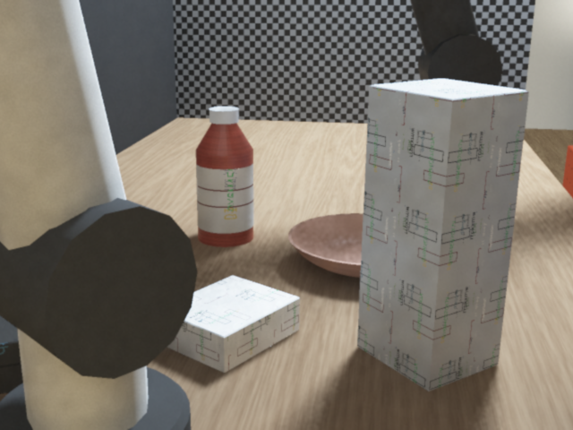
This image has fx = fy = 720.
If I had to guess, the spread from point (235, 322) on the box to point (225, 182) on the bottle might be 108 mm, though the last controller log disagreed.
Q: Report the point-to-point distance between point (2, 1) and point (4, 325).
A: ~270 mm
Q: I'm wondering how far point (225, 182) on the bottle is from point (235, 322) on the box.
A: ~239 mm
